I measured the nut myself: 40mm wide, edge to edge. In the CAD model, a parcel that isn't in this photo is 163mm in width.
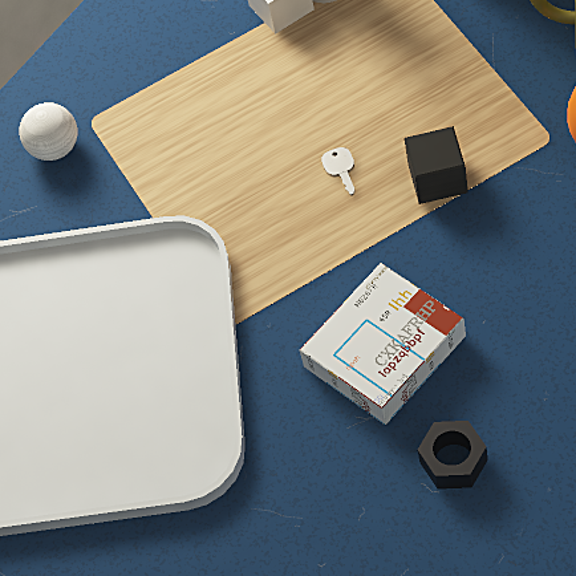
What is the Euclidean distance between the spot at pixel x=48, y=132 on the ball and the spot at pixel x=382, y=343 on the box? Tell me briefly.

280mm

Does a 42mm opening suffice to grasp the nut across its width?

Yep.

